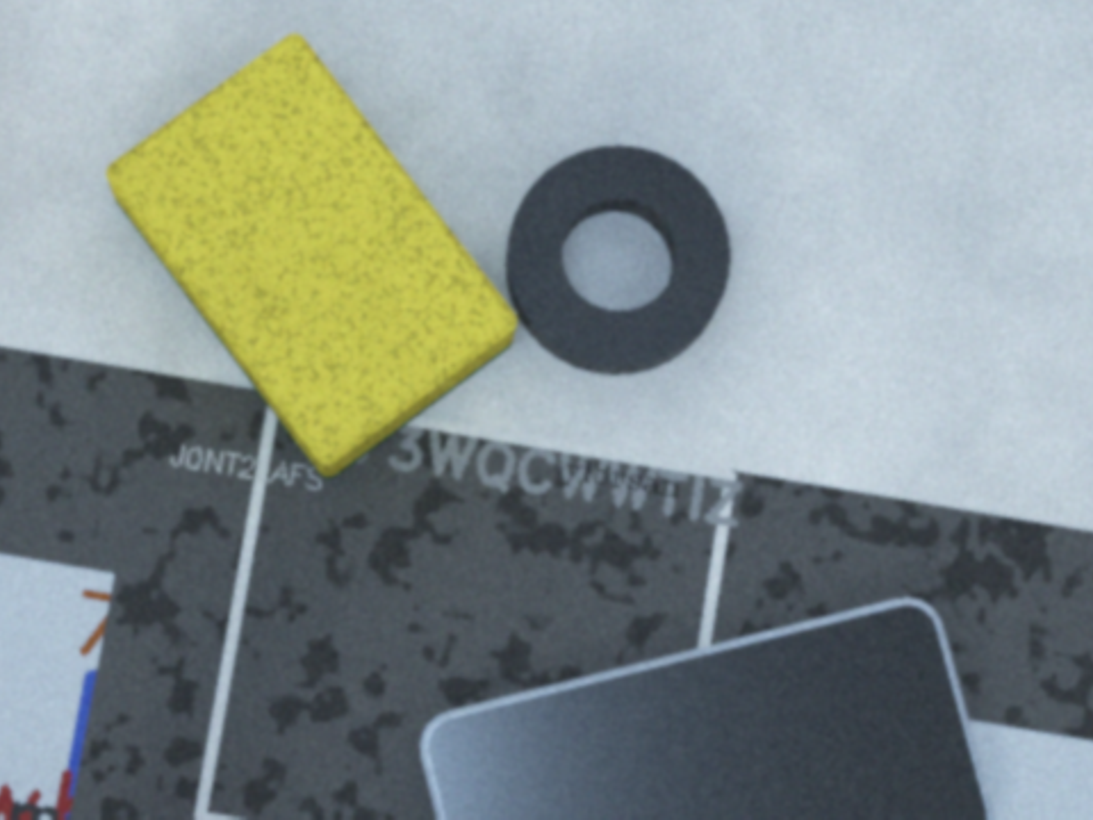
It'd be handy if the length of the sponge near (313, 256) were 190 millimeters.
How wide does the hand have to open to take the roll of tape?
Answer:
roughly 63 millimeters
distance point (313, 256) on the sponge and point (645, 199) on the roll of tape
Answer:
Roughly 97 millimeters in a straight line.
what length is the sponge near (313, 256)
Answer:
Approximately 107 millimeters.
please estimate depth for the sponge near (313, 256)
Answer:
Estimated at 1029 millimeters.
